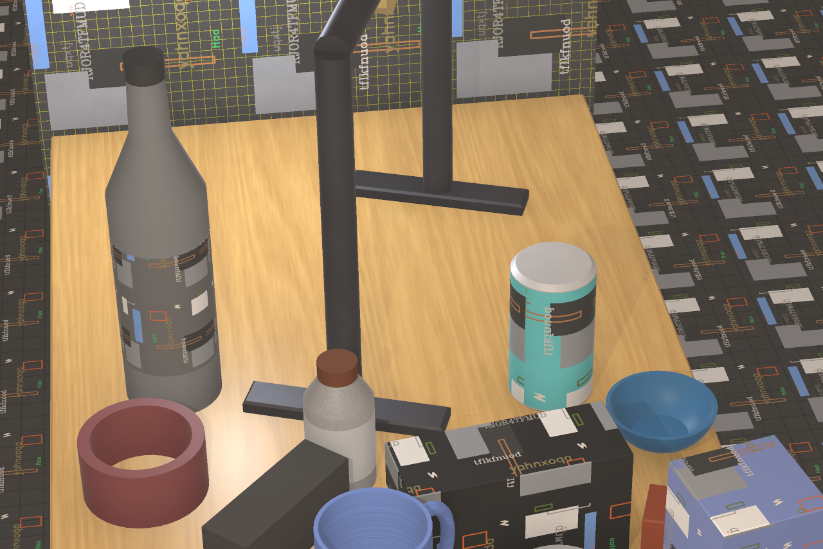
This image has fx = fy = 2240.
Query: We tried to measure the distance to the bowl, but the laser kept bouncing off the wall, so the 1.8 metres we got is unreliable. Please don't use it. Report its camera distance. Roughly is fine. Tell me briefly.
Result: The z-distance from the camera to the bowl is 1.7 metres.
